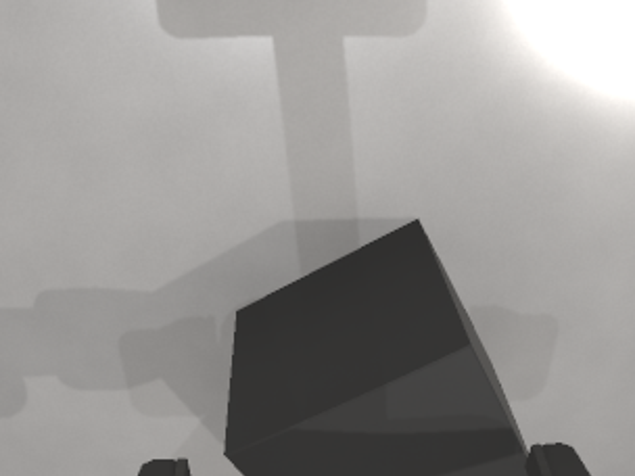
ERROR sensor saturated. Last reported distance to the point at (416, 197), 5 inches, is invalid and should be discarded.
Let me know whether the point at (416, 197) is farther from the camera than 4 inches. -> Yes.
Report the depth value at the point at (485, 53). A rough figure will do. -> 5 inches.
